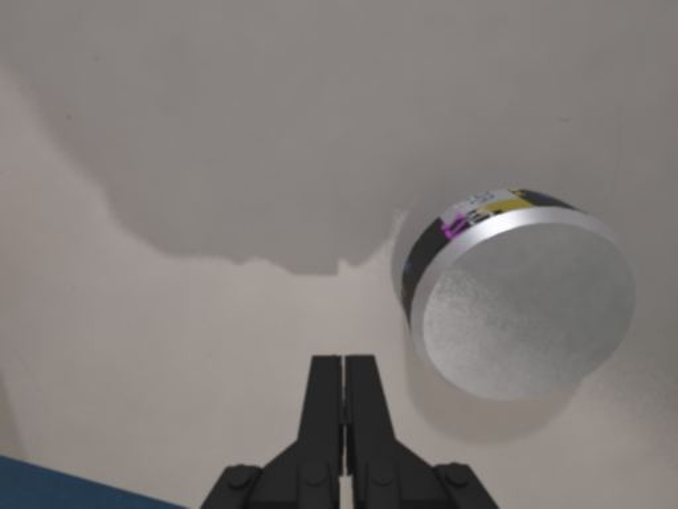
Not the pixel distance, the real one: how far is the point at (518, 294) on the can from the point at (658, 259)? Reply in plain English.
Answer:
Just about 8.5 centimeters.
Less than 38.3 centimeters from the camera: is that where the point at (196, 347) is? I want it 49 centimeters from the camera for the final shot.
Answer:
yes
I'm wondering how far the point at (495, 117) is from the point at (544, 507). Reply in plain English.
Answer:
approx 23.7 centimeters
